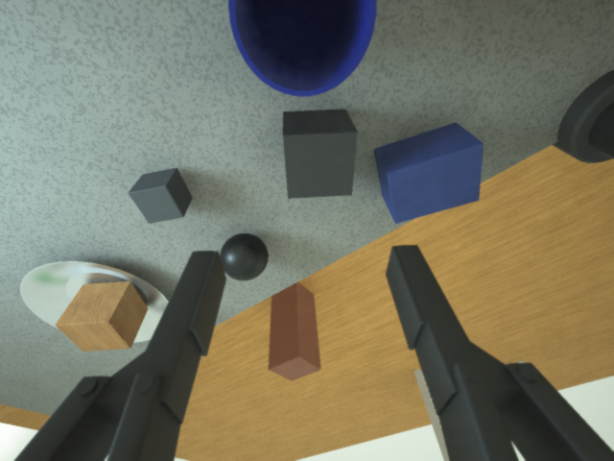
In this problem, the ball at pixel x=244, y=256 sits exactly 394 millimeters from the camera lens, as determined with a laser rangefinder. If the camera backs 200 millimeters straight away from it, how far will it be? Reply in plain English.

It works out to 594 millimeters.

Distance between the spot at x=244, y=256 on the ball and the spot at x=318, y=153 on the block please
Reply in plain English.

Taking depth into account, the spot at x=244, y=256 on the ball and the spot at x=318, y=153 on the block are 184 millimeters apart.

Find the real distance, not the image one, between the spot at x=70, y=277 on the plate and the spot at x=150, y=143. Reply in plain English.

The direct distance between the spot at x=70, y=277 on the plate and the spot at x=150, y=143 works out to 303 millimeters.

